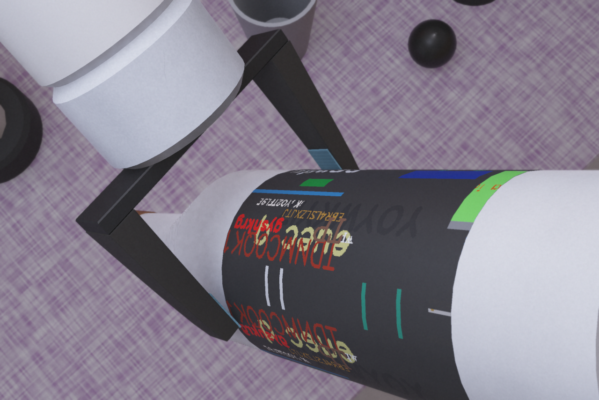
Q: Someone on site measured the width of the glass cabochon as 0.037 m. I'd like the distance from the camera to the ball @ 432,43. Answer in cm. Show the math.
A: Physical span ≈ 3.9 cm
Edges: (407, 43), (456, 43)
Apparent span = 456 − 407 = 49 px
Focal length ≈ 740 px
Depth = focal length × physical span ÷ apparent span = 740 × 3.9 ÷ 49 = 58.9 cm
